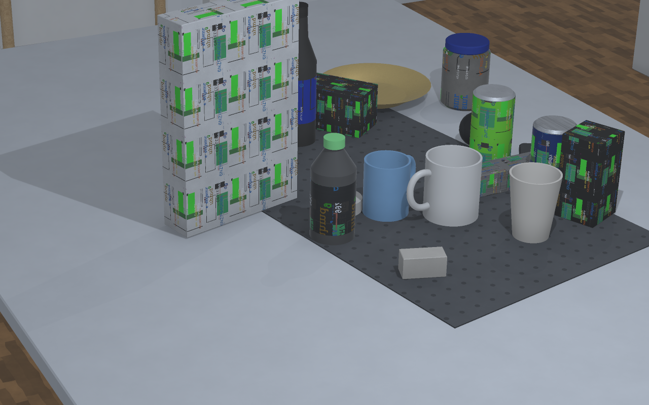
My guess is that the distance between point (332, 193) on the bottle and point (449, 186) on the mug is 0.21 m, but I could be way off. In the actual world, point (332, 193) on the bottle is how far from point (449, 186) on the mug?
0.18 m
